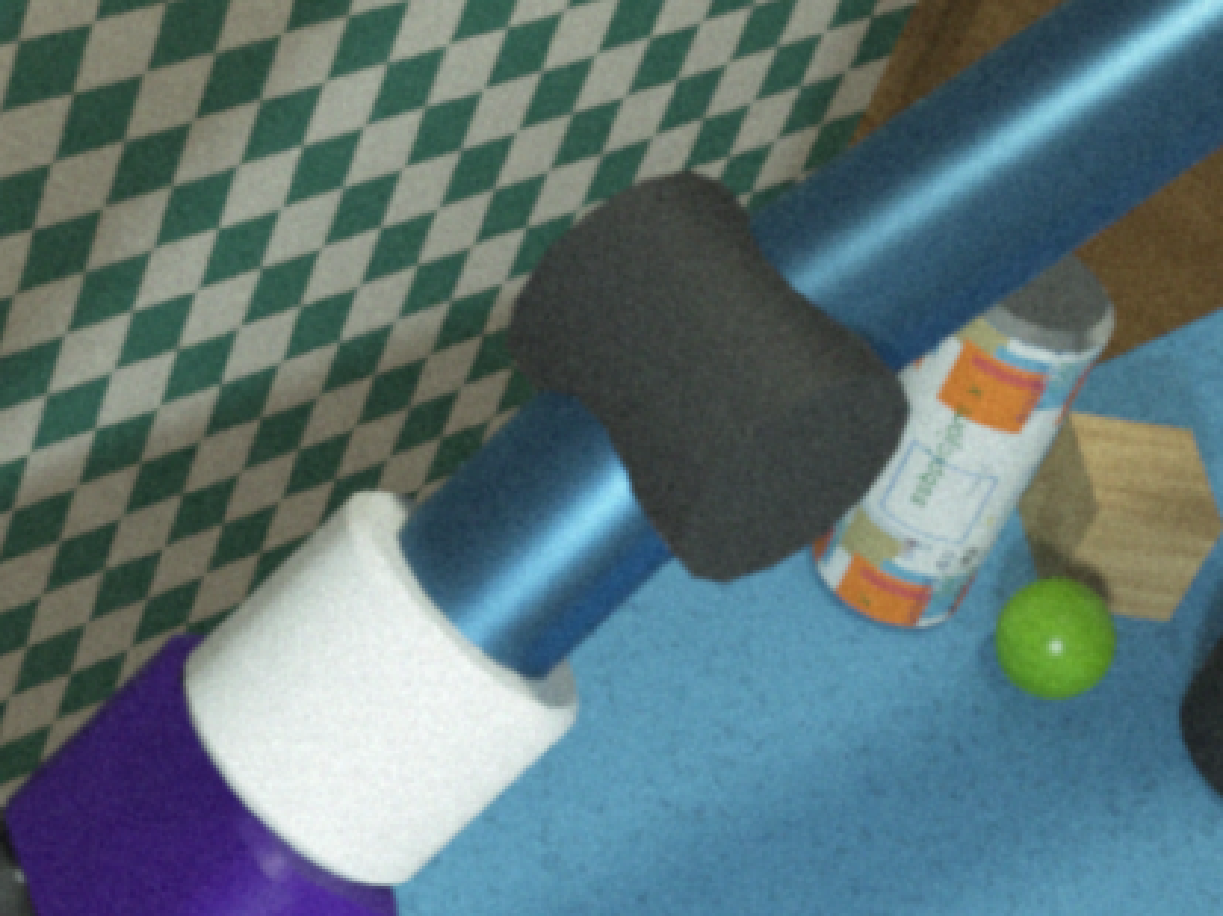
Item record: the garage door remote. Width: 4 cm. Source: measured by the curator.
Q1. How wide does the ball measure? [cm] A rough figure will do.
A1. 4 cm

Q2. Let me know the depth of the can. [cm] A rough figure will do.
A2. 114 cm

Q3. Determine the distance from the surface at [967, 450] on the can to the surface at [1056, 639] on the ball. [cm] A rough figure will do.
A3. 7 cm

